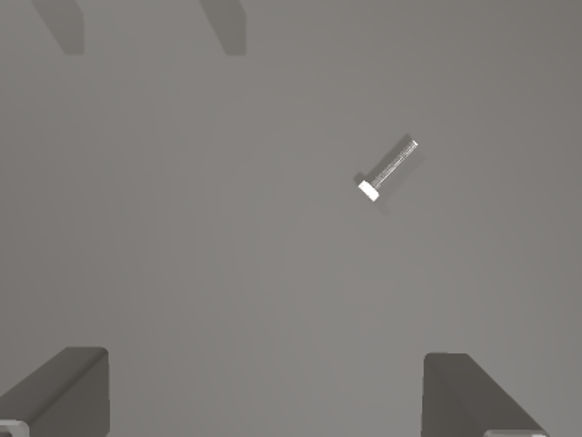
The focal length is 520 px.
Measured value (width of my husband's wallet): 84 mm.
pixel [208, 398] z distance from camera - 308 mm
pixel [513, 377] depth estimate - 309 mm
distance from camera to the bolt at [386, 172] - 291 mm
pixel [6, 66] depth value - 290 mm
